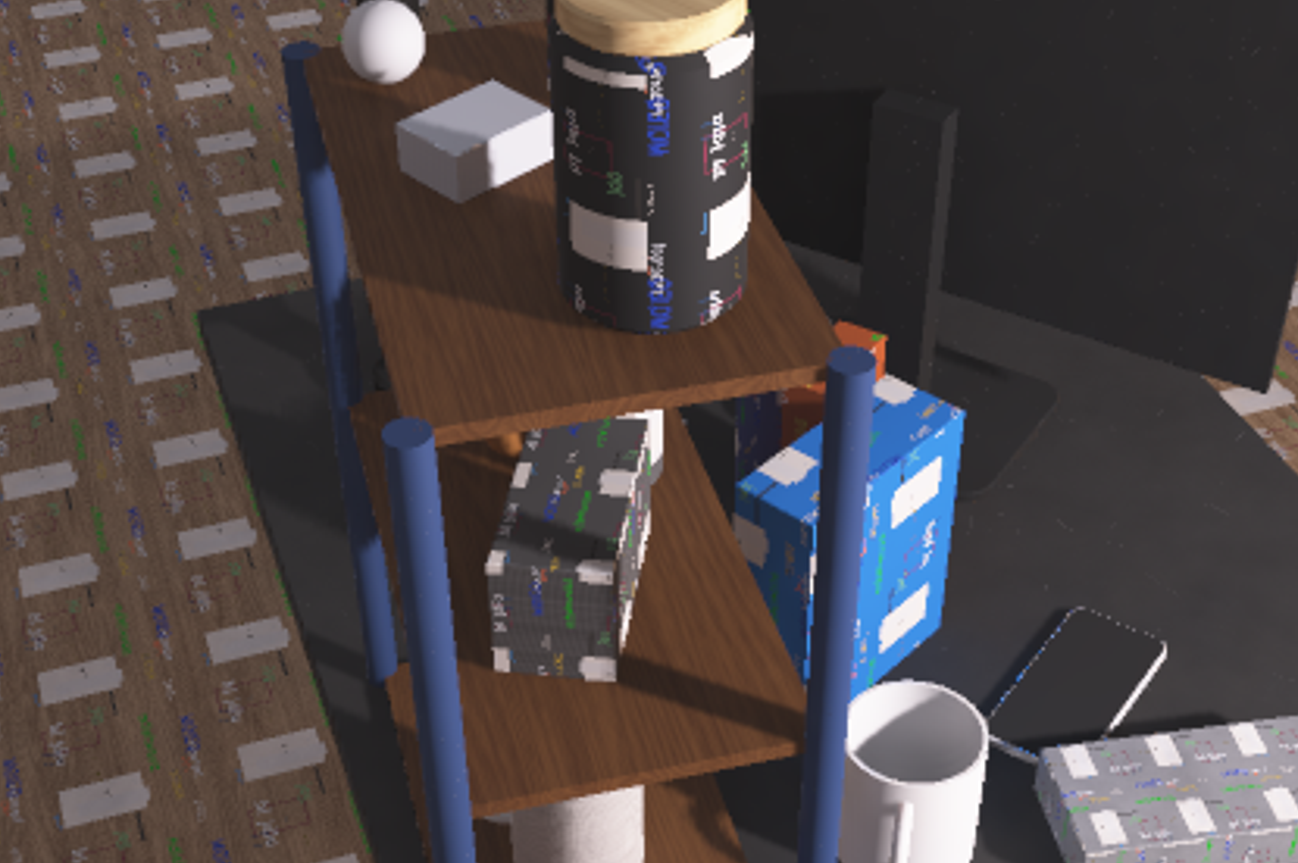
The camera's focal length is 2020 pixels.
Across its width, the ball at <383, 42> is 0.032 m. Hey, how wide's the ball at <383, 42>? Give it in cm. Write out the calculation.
Real span ≈ 3.2 cm (from the question)
So the width is 3.2 cm.
